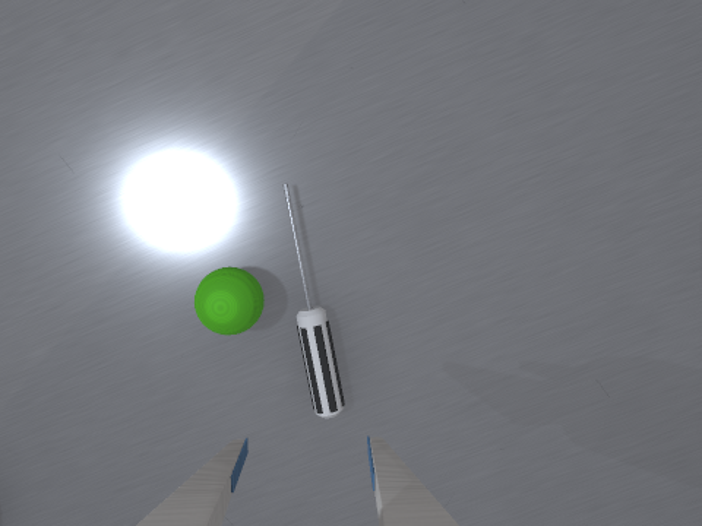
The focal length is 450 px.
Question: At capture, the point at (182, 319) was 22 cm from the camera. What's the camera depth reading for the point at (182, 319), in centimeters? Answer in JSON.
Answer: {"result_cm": 22}

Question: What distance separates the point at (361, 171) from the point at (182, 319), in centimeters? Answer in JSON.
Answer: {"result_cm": 11.5}

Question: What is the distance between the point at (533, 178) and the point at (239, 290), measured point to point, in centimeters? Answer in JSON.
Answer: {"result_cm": 14.6}

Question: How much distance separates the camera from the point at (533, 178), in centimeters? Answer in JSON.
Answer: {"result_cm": 21.4}

